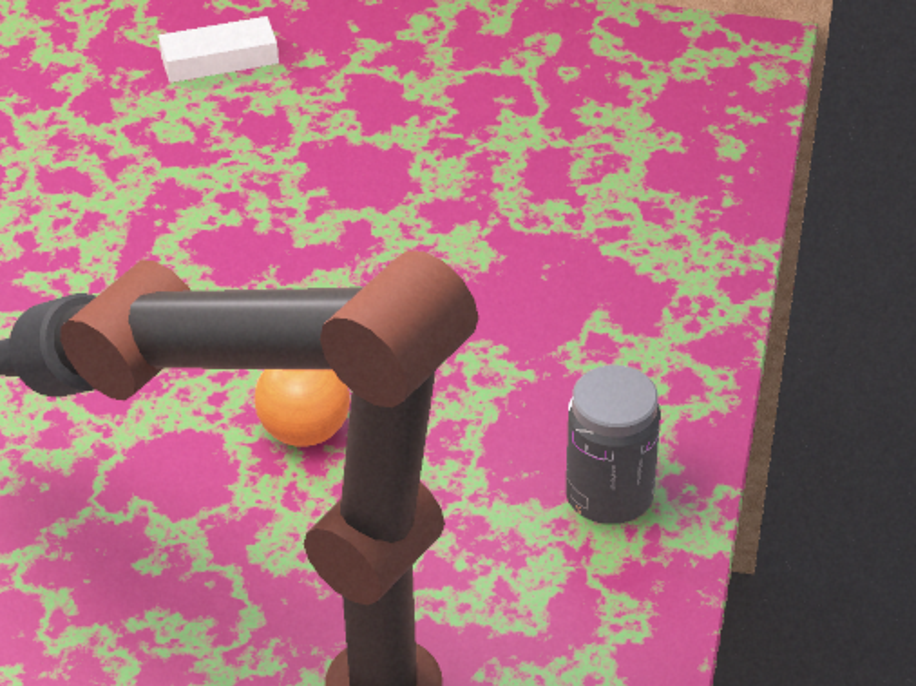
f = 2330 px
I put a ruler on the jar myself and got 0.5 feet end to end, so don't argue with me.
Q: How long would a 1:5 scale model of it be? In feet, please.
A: 0.1
